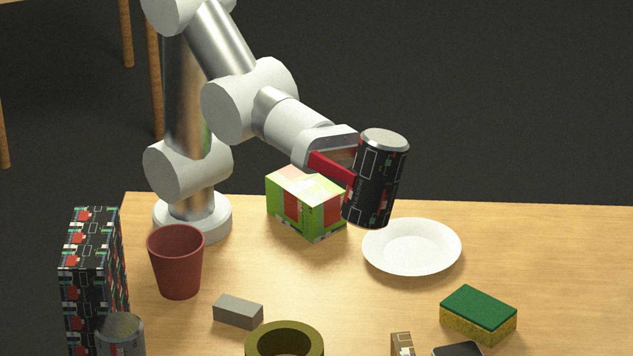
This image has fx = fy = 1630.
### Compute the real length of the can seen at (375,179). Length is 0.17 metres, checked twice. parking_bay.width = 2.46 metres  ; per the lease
0.17 metres

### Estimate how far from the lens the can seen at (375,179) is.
2.7 metres

